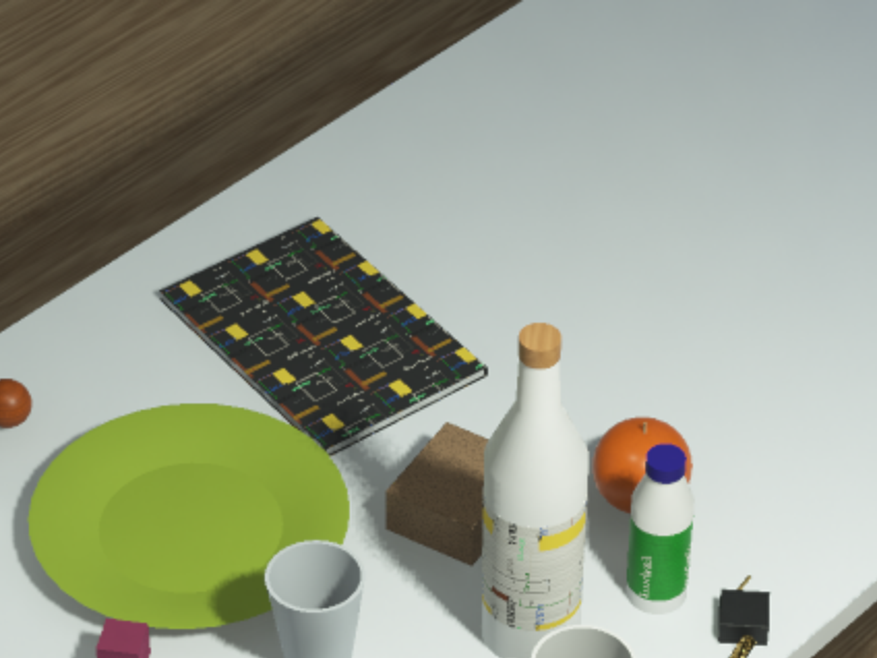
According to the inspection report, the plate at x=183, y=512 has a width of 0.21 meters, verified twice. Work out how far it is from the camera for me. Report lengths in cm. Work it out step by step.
Physical size: about 21.0 cm (your figure)
Endpoints: (29, 516), (348, 516)
Size in the image = 348 - 29 = 319 px
Focal length: about 3180 px
Depth = focal length * physical size / size in the image = 3180 * 21.0 / 319 = 209.3 cm
